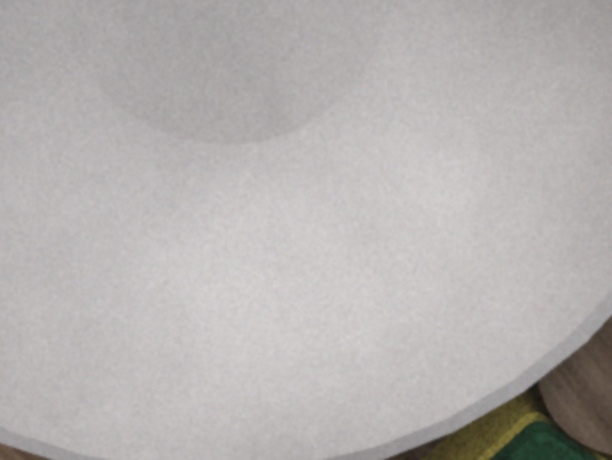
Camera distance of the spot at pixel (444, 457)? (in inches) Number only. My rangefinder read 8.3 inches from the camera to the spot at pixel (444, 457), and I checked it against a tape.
8.3
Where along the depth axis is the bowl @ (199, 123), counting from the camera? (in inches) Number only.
7.1
